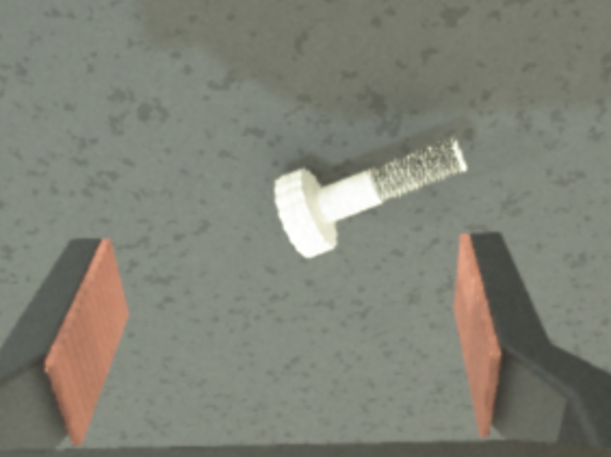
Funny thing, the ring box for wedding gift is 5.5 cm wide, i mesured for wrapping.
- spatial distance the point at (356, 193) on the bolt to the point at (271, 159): 3 cm.
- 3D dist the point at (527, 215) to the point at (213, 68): 11 cm.
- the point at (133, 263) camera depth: 23 cm.
